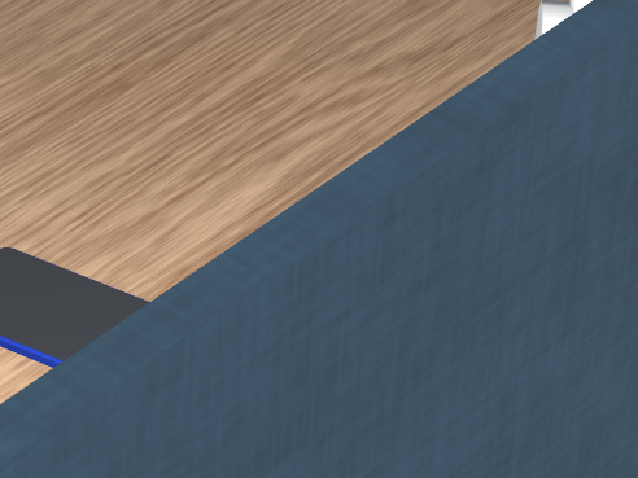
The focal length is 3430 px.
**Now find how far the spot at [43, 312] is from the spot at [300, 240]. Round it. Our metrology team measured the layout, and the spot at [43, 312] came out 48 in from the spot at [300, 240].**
48 in

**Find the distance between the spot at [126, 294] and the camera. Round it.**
around 109 in

